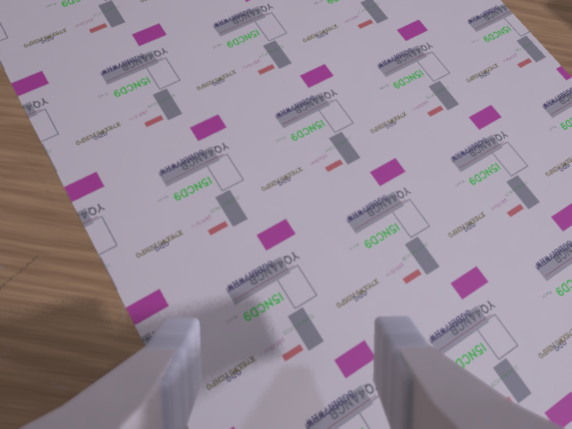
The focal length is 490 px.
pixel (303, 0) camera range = 22.1 centimeters
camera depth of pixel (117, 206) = 18 centimeters
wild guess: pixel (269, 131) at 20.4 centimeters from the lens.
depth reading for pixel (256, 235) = 18 centimeters
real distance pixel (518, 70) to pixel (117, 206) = 17.9 centimeters
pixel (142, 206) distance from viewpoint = 18 centimeters
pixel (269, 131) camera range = 19.6 centimeters
